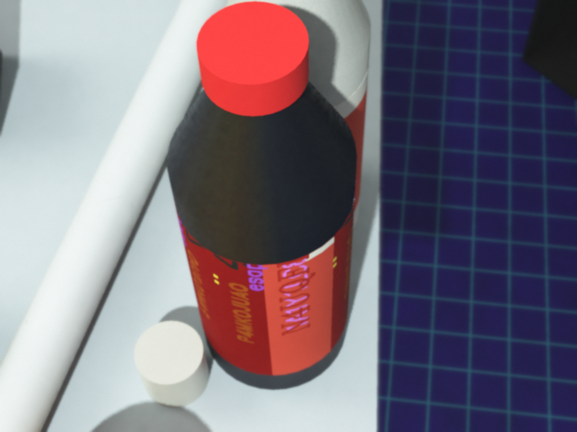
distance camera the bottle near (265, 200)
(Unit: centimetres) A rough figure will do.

about 27 cm

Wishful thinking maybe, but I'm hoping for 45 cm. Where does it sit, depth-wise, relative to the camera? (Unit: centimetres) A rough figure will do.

about 27 cm

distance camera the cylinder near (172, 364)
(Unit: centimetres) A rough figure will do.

about 36 cm

